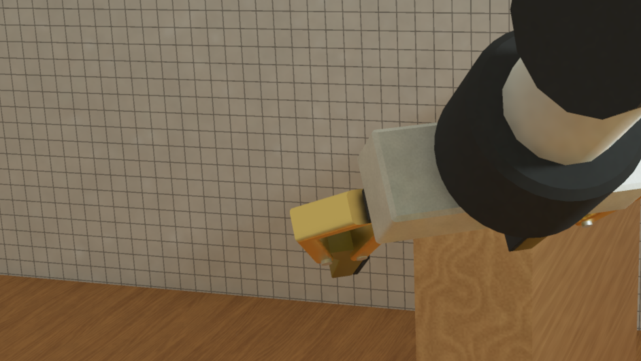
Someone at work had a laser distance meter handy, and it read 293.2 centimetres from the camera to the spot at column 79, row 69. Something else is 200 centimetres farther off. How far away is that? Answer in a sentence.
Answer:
It works out to 493.2 centimetres.
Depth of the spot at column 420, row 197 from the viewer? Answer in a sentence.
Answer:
It's 48.9 centimetres away.
